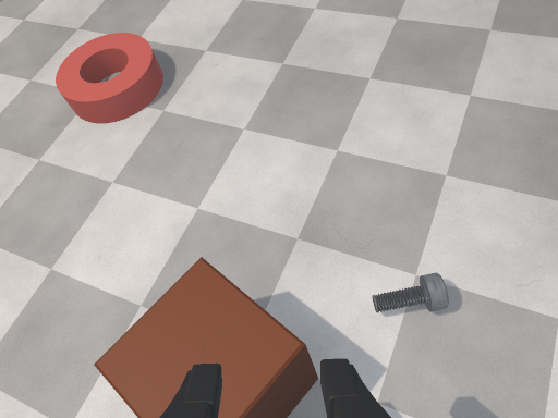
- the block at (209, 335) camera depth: 153 mm
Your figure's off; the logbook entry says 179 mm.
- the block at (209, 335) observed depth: 179 mm
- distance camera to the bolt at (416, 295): 223 mm
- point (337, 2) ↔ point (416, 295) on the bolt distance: 260 mm
